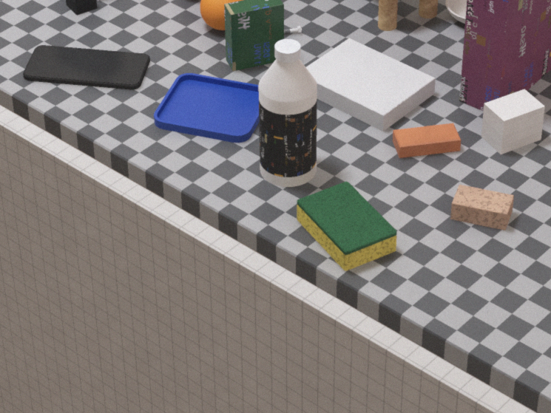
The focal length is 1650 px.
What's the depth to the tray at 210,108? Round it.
2.1 m.
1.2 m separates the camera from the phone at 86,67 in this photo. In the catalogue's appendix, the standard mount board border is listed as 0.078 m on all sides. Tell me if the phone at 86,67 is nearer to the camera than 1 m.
No.
